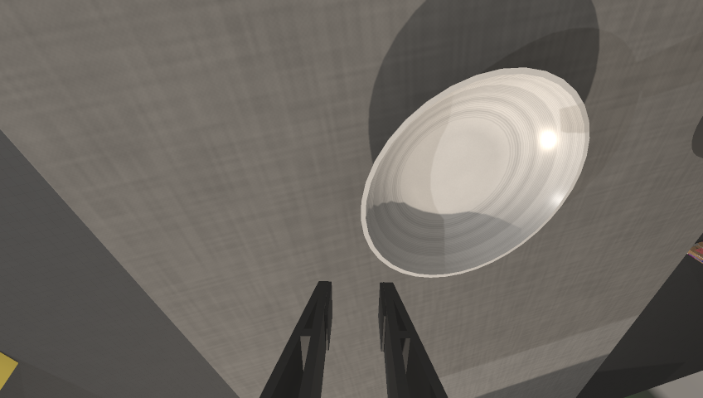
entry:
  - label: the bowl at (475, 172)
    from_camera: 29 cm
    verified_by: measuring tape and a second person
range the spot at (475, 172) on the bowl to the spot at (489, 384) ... 57.4 cm.
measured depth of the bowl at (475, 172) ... 29 cm.
